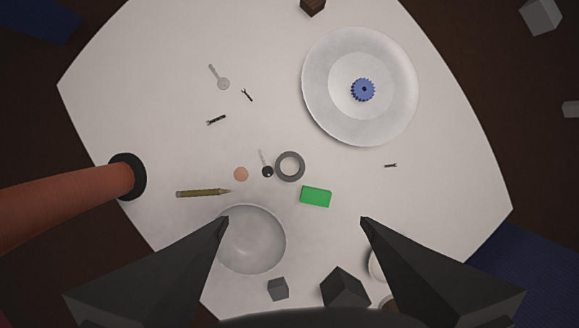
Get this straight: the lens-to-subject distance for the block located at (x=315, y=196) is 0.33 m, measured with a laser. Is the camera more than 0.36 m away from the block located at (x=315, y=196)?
no
